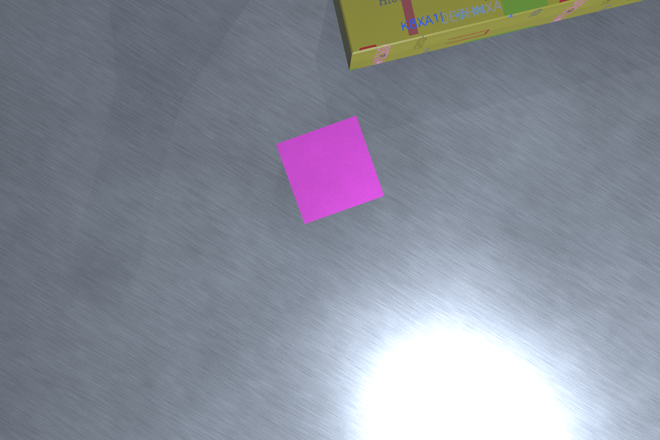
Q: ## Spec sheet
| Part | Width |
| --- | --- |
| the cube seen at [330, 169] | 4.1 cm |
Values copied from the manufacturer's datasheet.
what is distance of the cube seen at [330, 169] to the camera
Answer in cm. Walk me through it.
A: Real size ≈ 4.1 cm (your figure)
Edges: (290, 184), (369, 155)
Size in the image = √((369 − 290)² + (184 − 155)²) = 84 px
Focal length ≈ 510 px
Distance = focal length × real size / size in the image = 510 × 4.1 / 84 = 24.9 cm
